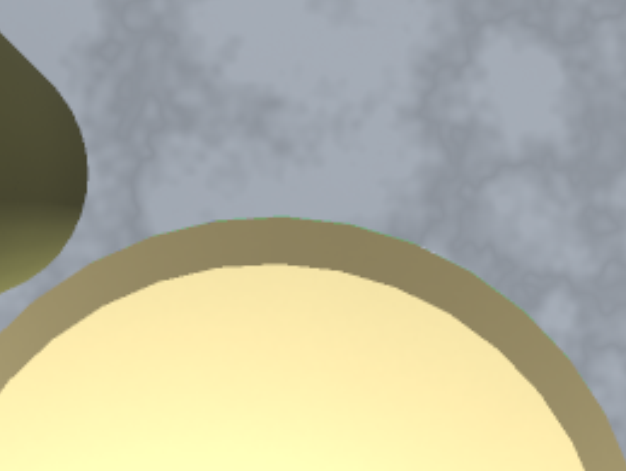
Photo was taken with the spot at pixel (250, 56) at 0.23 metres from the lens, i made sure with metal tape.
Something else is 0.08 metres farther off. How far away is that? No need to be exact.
That comes to 0.31 metres.
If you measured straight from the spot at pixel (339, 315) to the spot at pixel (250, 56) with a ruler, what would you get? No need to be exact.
0.13 metres
